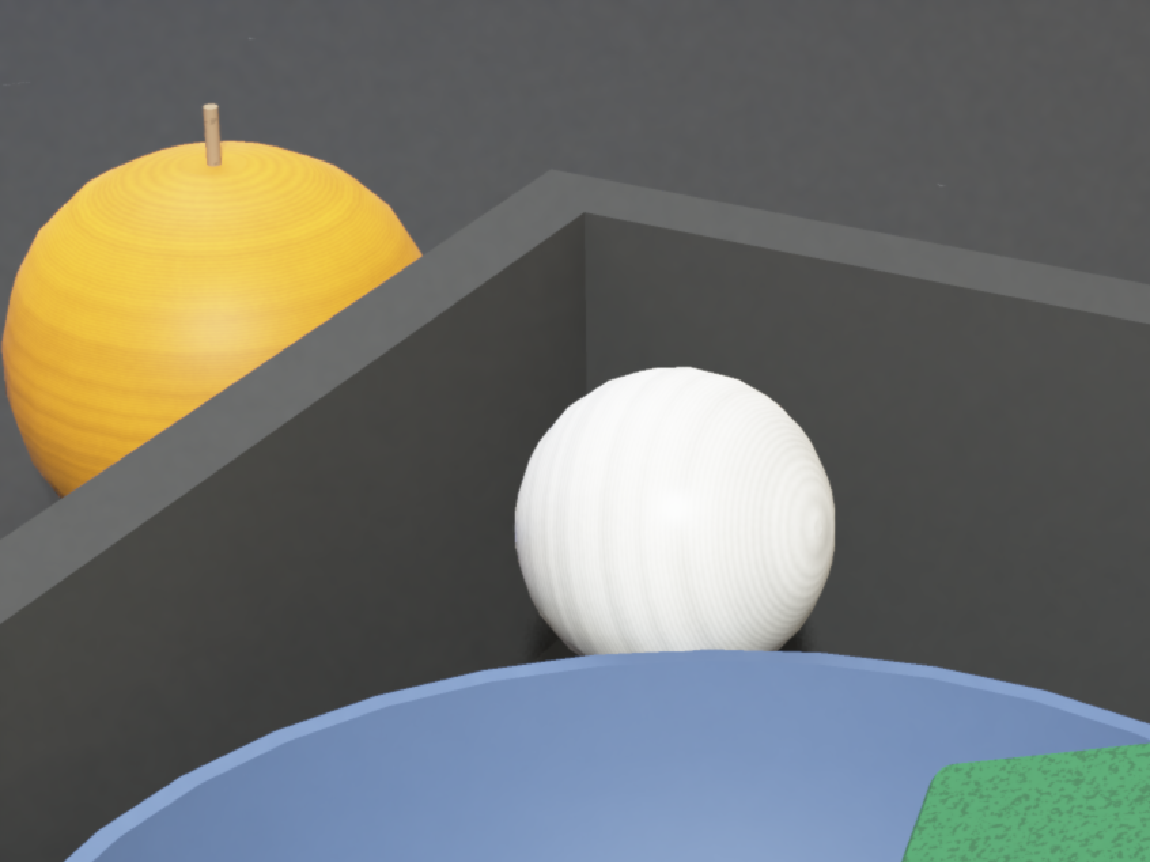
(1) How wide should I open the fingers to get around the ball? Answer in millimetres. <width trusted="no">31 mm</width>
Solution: approx. 42 mm
